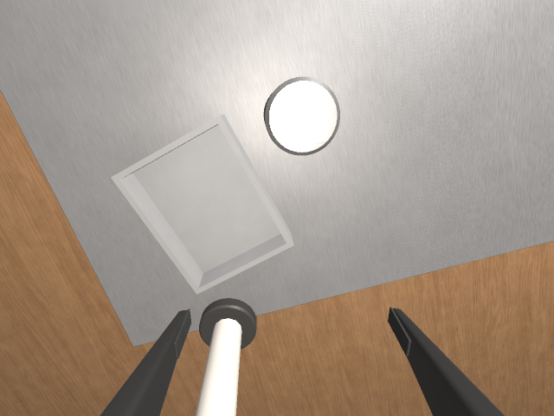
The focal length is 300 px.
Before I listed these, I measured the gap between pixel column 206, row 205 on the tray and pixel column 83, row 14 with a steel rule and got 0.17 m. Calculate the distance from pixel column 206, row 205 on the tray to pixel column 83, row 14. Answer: The answer is 0.17 m.
